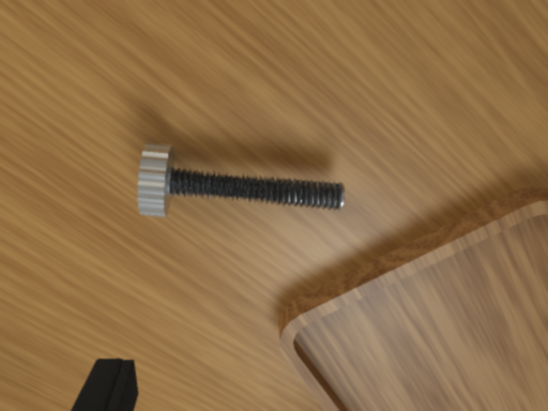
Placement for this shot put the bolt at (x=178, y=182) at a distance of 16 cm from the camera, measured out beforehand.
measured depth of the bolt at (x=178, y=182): 16 cm.
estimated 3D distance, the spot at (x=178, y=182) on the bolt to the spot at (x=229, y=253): 4 cm.
